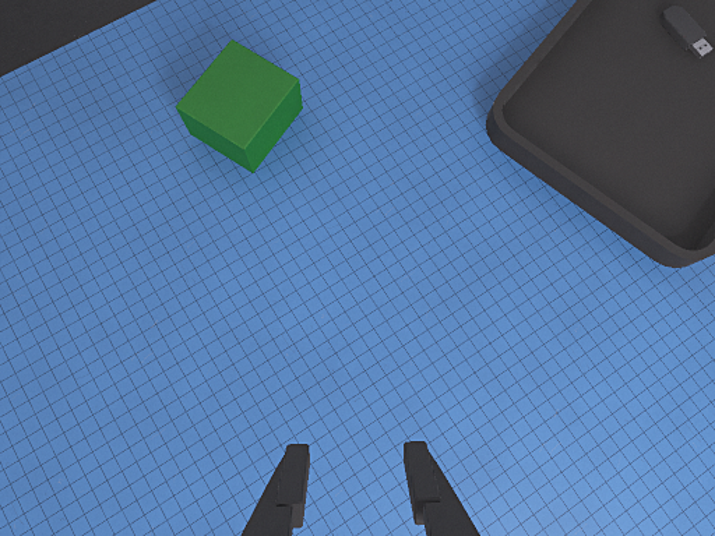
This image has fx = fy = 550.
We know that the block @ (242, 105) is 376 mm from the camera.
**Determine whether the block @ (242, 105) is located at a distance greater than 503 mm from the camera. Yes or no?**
No.

